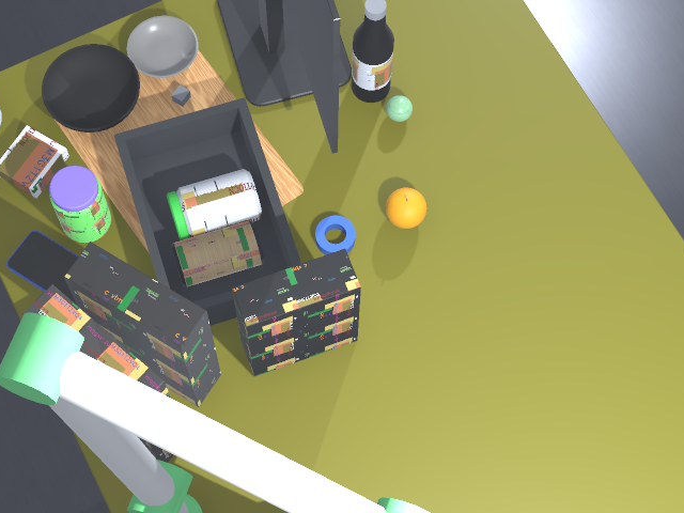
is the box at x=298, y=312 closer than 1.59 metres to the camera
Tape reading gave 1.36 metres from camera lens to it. yes
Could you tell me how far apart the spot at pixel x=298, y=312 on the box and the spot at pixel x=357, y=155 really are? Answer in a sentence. The spot at pixel x=298, y=312 on the box and the spot at pixel x=357, y=155 are 0.29 metres apart.
